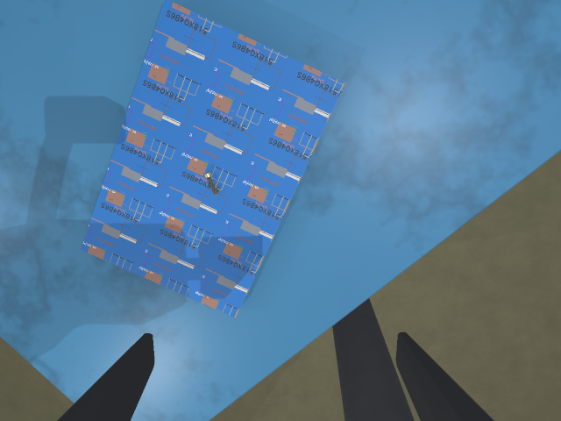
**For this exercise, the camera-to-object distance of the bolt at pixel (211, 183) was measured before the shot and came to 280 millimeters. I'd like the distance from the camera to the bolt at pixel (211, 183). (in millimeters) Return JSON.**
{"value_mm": 280}

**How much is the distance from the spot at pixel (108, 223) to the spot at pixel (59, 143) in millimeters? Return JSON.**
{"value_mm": 76}

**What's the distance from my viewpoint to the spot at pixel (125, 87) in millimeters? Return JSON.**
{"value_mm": 288}

